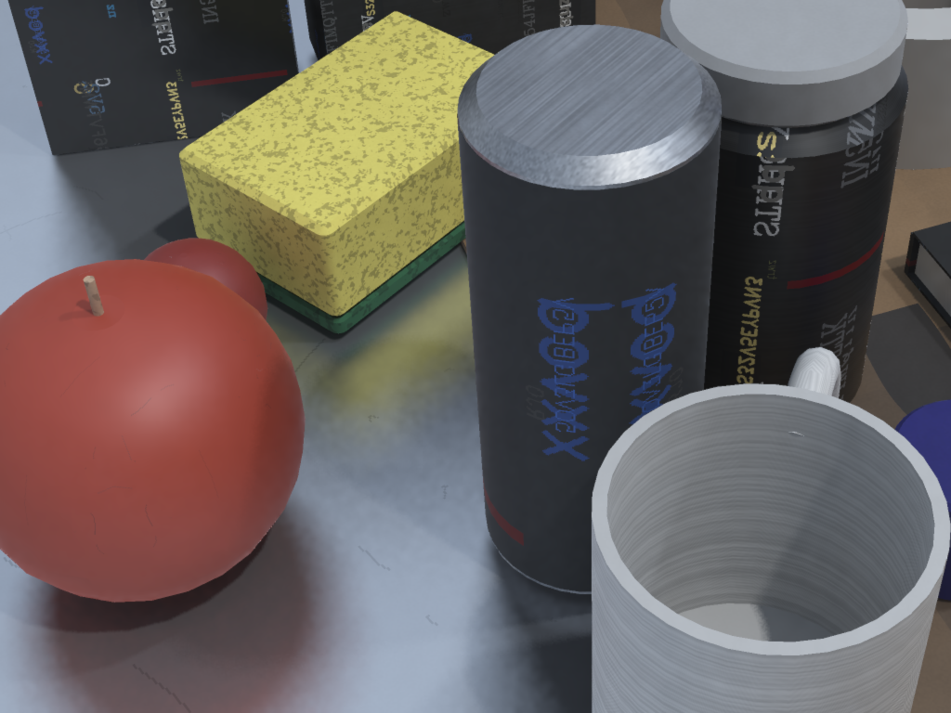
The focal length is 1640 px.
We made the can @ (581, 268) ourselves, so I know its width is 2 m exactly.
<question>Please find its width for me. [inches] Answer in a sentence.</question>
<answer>That 2 m doesn't fit this picture. I'd estimate 2in.</answer>
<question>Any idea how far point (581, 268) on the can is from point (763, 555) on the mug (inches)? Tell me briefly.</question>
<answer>About 4in.</answer>
